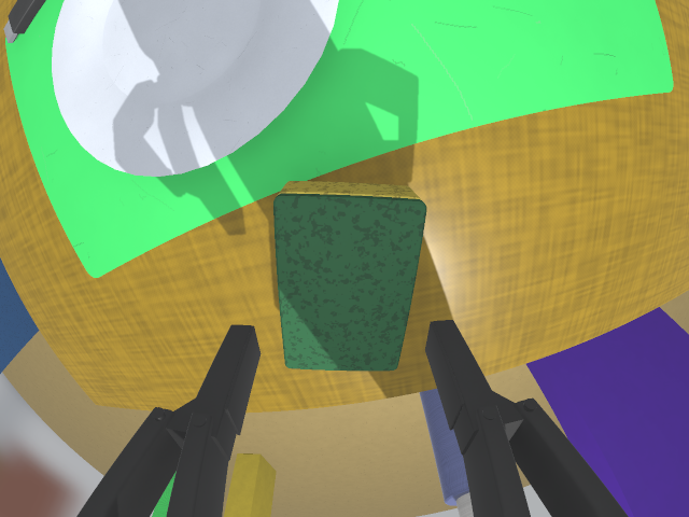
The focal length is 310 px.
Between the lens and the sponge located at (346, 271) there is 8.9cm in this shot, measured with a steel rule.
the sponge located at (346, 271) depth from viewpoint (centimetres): 8.9
